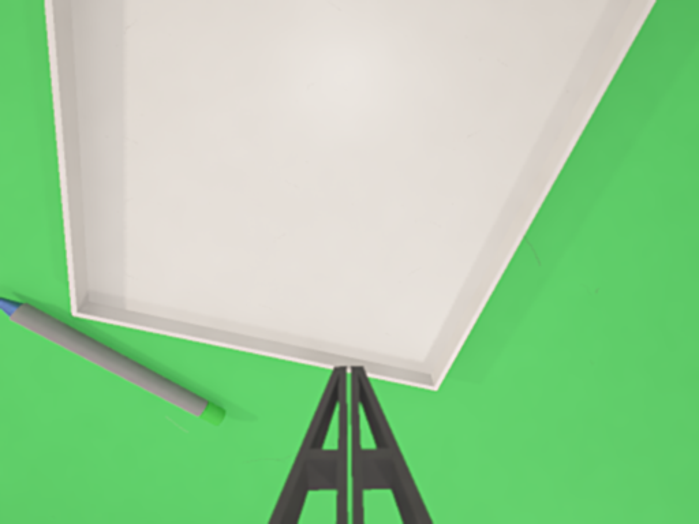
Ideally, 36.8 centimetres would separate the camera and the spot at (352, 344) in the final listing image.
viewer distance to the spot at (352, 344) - 21.7 centimetres
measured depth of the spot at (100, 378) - 23.2 centimetres
